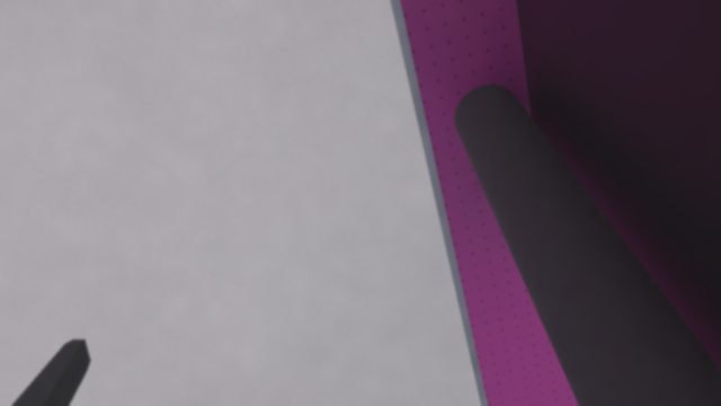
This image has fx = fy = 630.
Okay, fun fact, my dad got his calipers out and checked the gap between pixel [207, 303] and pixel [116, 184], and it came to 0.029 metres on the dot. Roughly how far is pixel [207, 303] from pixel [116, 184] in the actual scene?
0.029 metres
